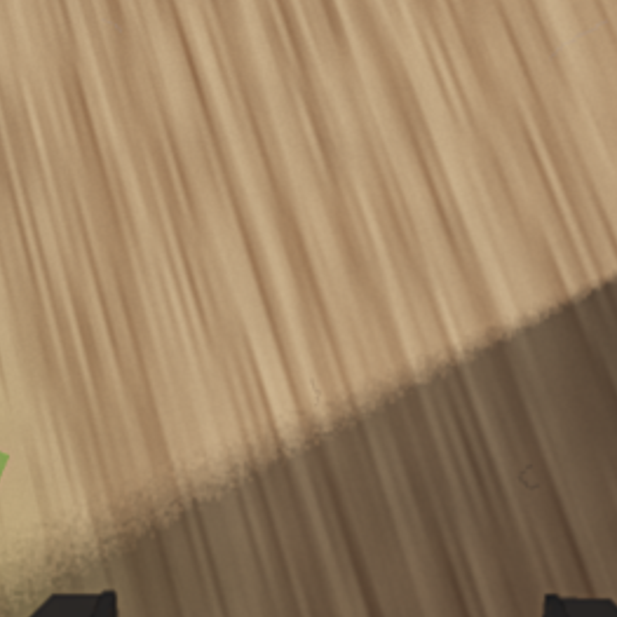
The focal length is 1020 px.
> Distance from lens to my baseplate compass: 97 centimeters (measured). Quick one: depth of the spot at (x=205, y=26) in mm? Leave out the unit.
232
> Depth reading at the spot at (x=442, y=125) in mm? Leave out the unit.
214
